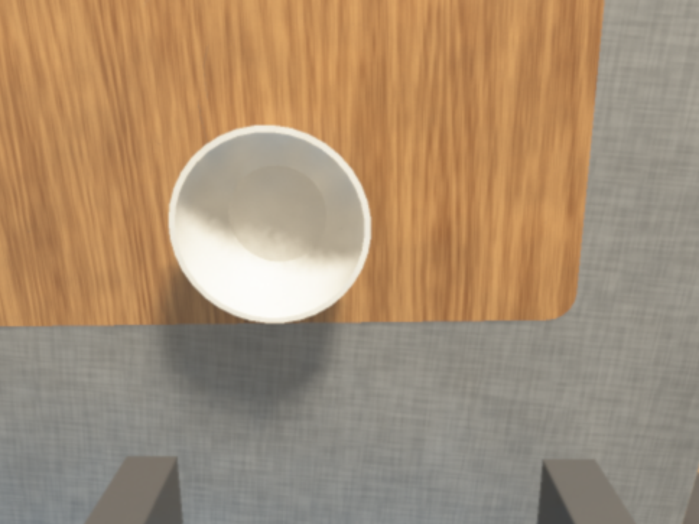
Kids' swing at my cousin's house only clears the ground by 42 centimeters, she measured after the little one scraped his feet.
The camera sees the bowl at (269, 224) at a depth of 35.5 centimeters.
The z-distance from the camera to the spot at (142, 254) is 36.6 centimeters.
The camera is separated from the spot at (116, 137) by 34.7 centimeters.
